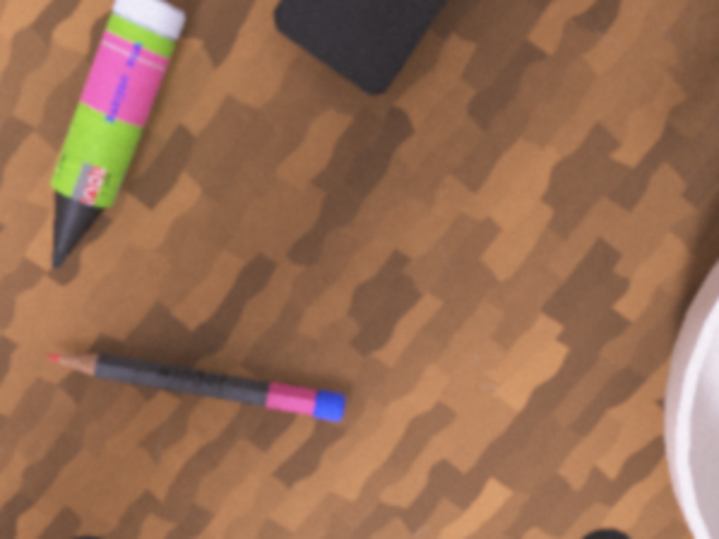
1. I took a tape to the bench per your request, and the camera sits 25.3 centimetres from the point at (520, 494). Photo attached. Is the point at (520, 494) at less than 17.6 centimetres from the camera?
no
